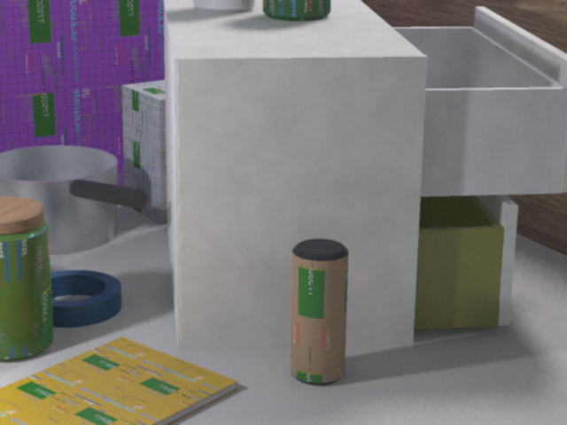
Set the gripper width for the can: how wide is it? 51 mm
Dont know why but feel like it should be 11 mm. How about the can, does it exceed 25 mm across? Yes
